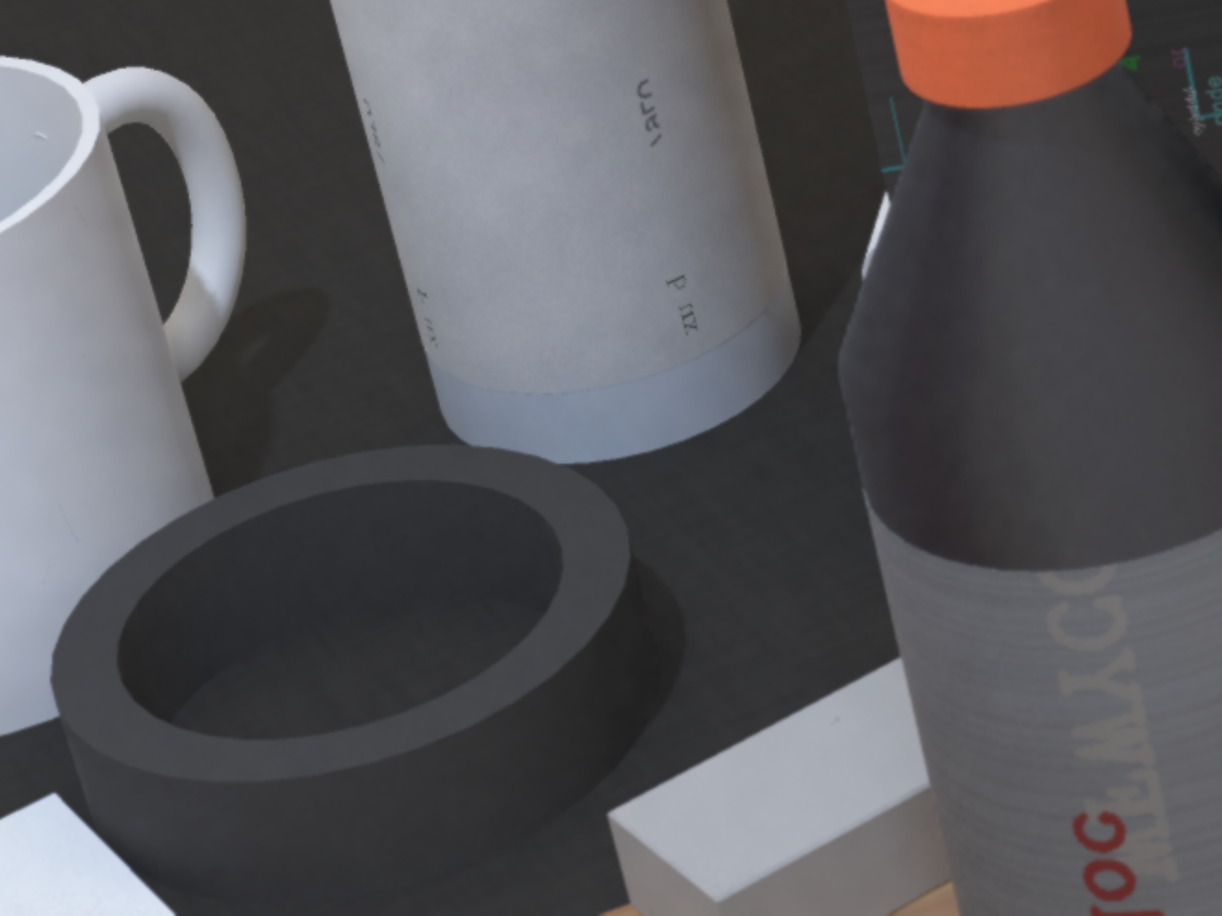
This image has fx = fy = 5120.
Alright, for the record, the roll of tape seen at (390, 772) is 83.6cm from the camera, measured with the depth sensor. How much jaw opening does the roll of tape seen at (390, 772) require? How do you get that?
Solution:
Depth = 83.6 cm (your figure)
Edge pixels: (75, 761), (640, 587)
Size in pixels = sqrt((640 - 75)**2 + (761 - 587)**2) = 591 px
Real size = depth * size in pixels / focal length = 83.6 * 591 / 5120 = 9.6 cm
